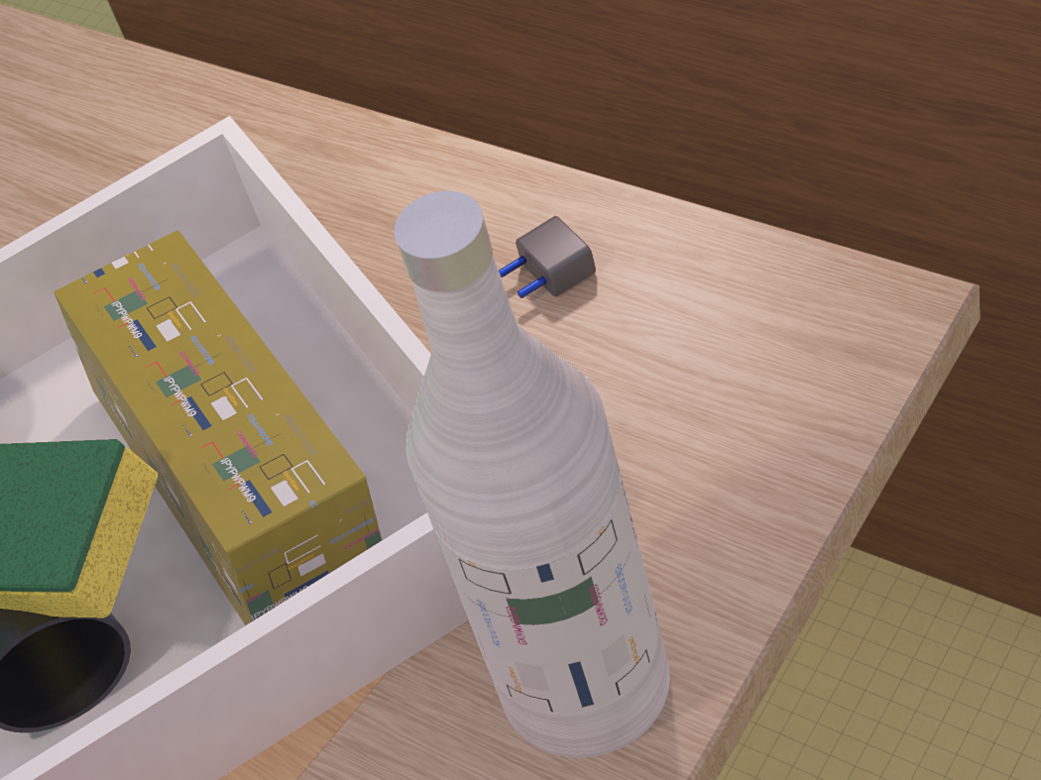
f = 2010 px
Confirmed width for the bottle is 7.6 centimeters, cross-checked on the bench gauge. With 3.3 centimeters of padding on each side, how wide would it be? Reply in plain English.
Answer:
That would be 14.2 centimeters.
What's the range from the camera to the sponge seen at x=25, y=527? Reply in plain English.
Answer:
92.3 centimeters from the camera.
